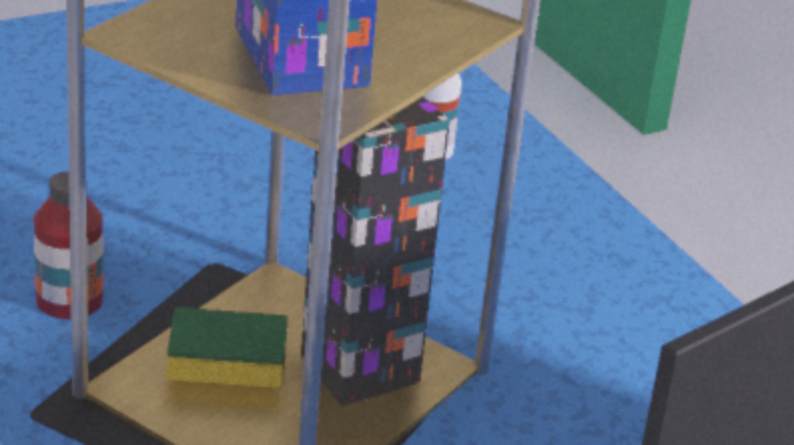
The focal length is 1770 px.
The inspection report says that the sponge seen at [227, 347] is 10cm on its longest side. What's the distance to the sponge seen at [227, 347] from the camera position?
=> The depth is 152cm.
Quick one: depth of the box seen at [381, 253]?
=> Depth: 144cm.
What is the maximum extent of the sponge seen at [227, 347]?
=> 10cm end to end.
